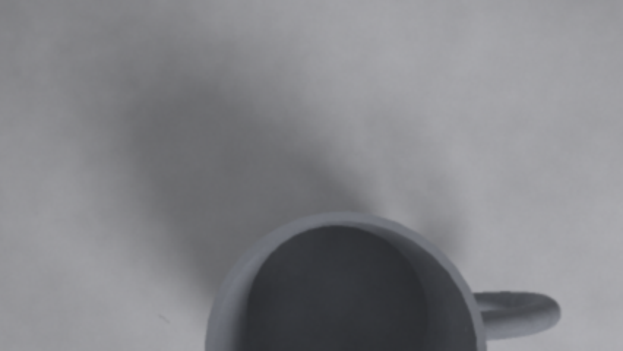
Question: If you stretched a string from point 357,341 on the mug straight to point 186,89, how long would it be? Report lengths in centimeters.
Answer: About 14.6 cm

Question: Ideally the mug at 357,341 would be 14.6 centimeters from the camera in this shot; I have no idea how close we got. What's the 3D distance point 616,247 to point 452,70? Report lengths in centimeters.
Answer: About 11.1 cm

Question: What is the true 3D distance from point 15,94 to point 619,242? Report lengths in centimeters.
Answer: About 29.9 cm

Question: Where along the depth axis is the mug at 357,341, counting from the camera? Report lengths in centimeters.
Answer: About 25.4 cm

